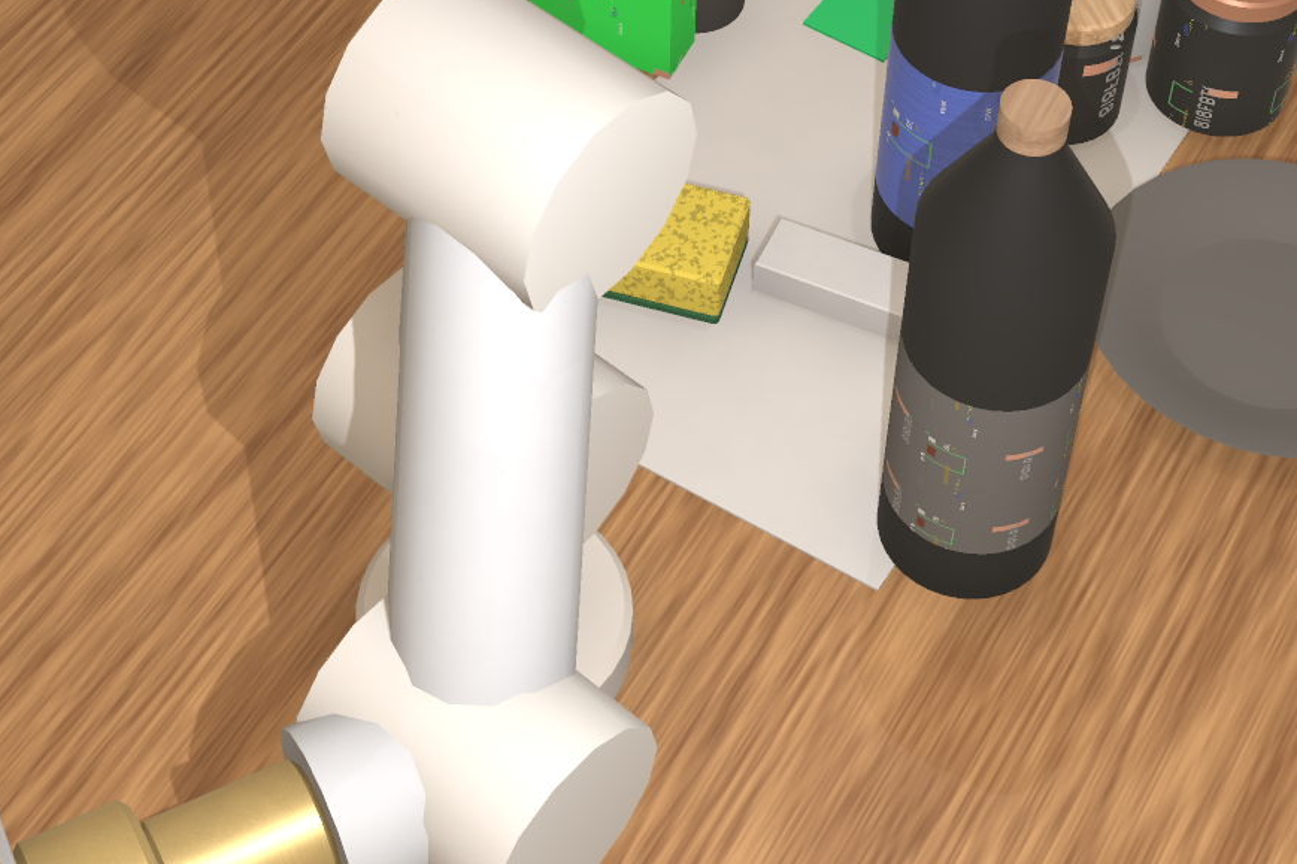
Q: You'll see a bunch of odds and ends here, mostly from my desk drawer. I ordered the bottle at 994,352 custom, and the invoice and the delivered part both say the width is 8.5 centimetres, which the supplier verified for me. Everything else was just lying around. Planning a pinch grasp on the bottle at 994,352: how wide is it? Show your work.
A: Real span: about 8.5 cm (your figure)
No estimate is needed, so the answer is 8.5 cm.
